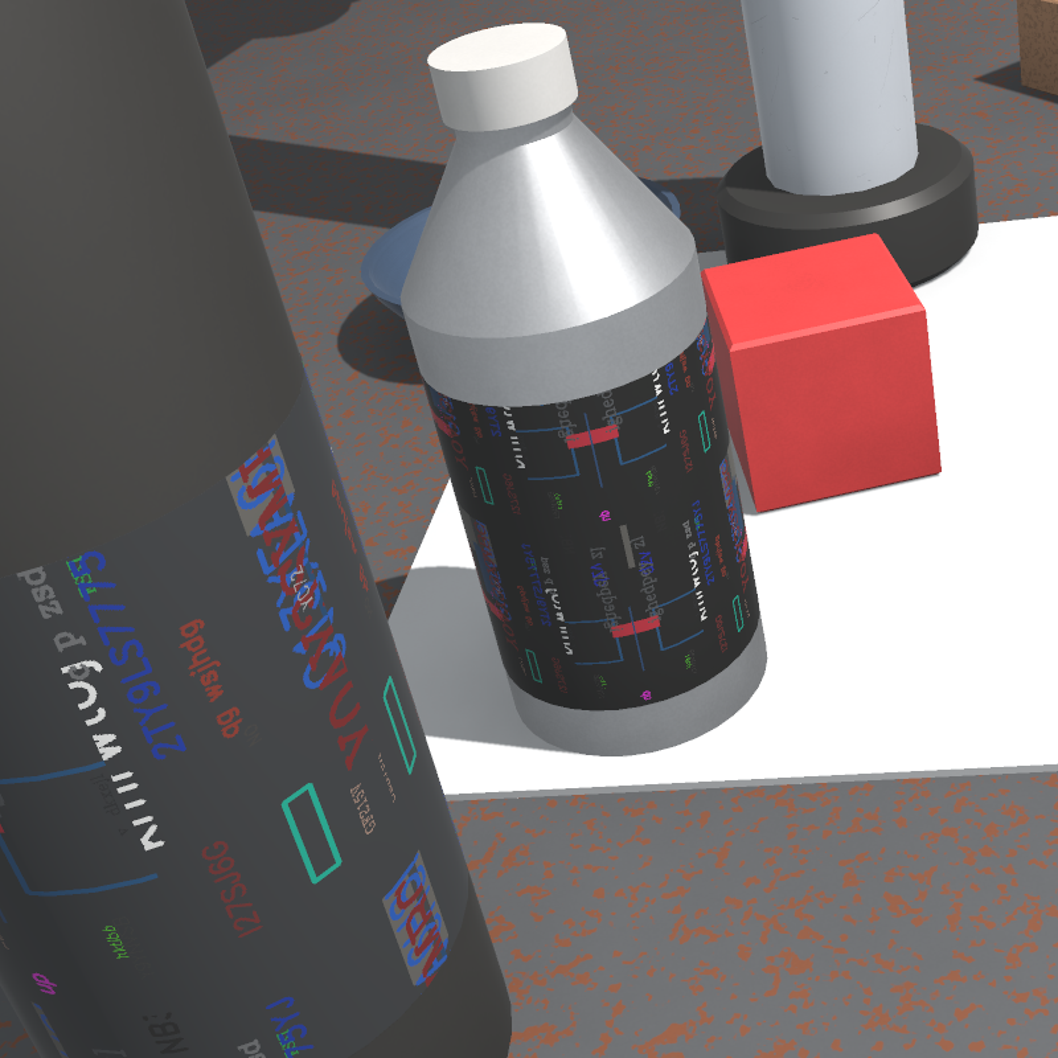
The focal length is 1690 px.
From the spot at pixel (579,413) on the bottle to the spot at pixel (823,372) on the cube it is 5 in.
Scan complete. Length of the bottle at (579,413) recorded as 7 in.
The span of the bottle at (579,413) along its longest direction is 7 in.
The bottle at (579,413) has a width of 3 in.
